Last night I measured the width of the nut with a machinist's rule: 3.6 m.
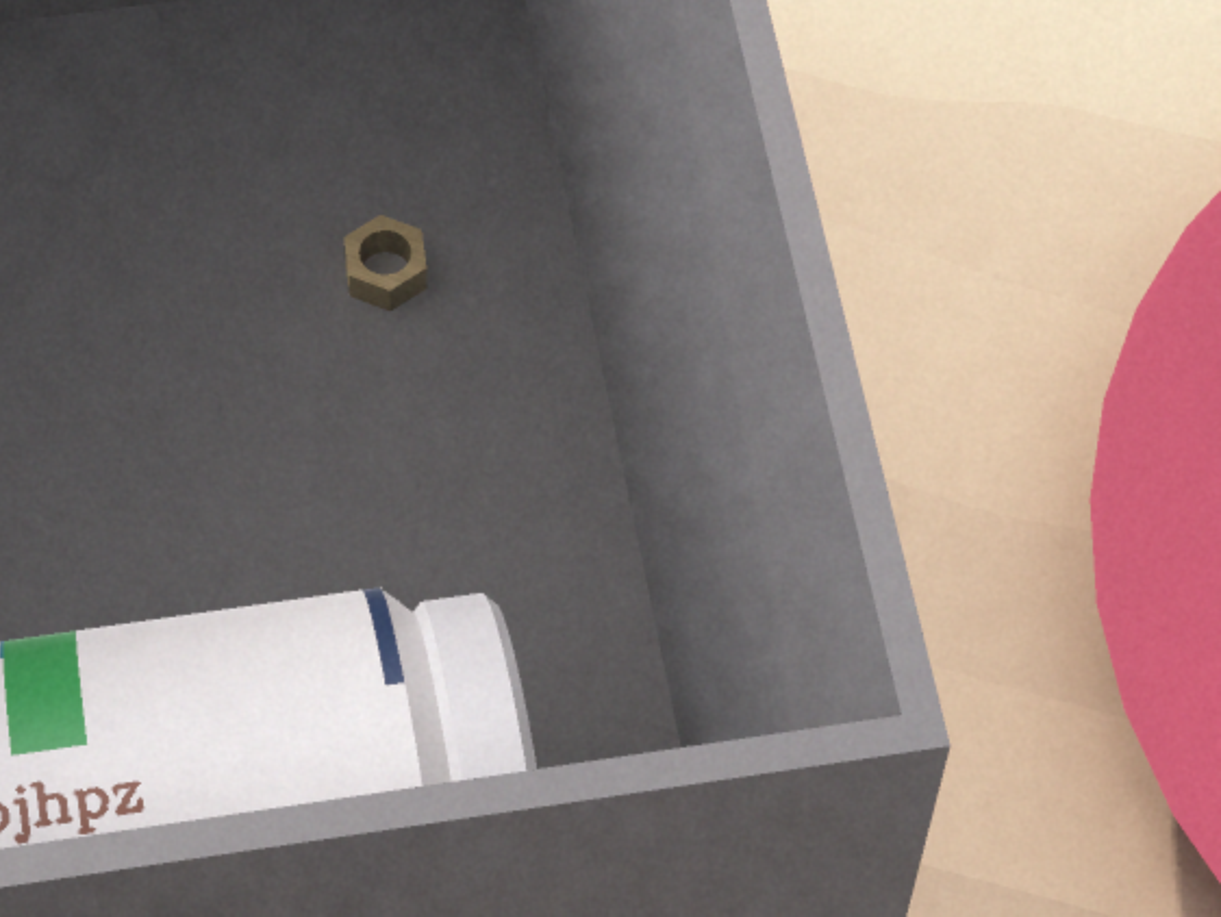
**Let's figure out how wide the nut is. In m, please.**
It looks closer to 0.016 m, so I'd double-check that 3.6 m.

